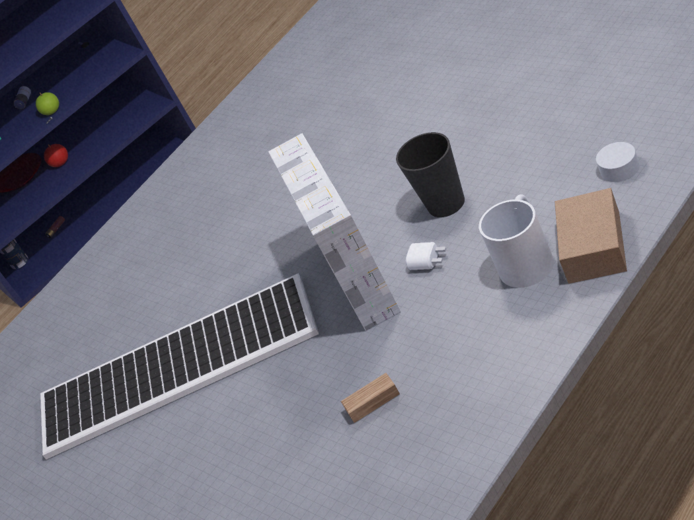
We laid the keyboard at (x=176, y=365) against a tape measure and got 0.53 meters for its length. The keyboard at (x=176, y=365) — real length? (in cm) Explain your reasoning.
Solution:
Actual span = 53.0 cm (your figure)
Answer: 53.0 cm
